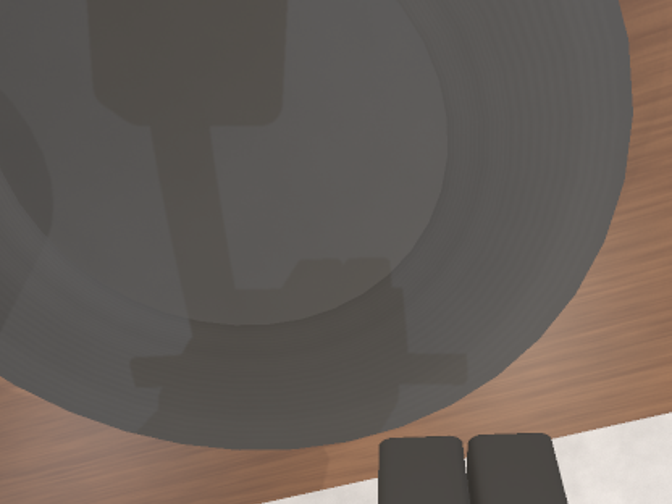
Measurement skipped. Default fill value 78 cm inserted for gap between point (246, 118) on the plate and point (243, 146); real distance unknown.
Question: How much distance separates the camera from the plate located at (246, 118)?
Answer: About 21.7 cm

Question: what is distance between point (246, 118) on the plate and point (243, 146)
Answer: About 0.9 cm

